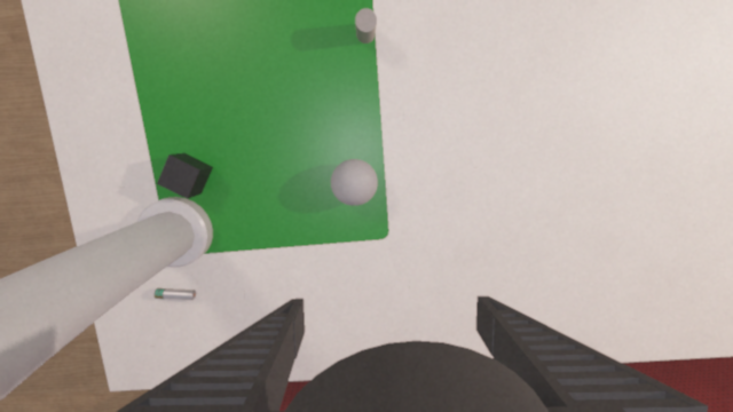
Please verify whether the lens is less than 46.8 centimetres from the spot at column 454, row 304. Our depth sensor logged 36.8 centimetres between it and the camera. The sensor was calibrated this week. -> Yes.
